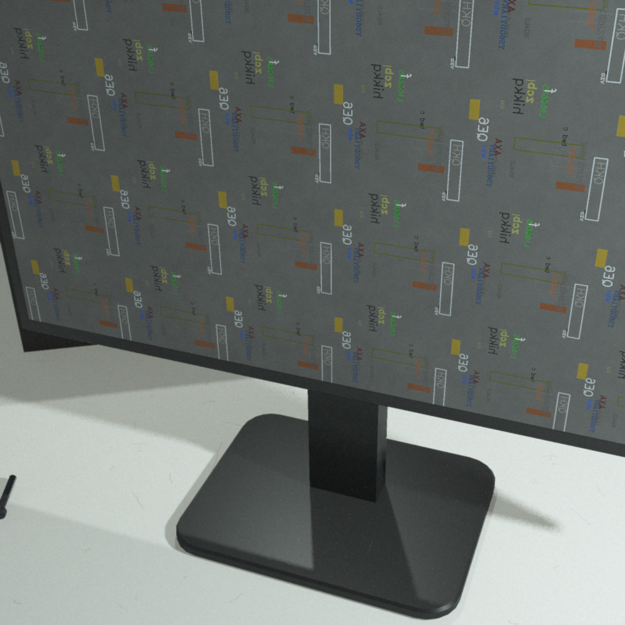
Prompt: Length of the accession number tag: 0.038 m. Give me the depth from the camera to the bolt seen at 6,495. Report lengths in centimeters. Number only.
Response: 76

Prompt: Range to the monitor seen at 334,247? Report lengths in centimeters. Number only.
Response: 62.5

